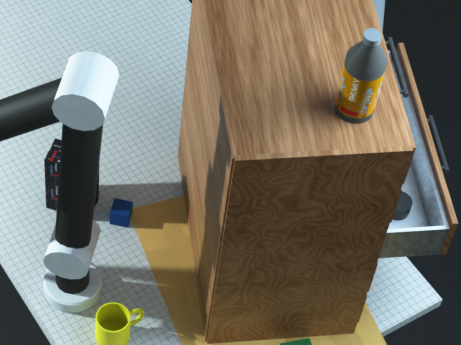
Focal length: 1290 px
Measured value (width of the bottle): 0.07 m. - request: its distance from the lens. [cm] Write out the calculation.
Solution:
Physical size ≈ 7.0 cm (as stated)
Opposite edges: (342, 70), (381, 81)
Size in pixels = √((381 − 342)² + (81 − 70)²) = 41 px
Distance = focal length × physical size / size in pixels = 1290 × 7.0 / 41 = 220.2 cm
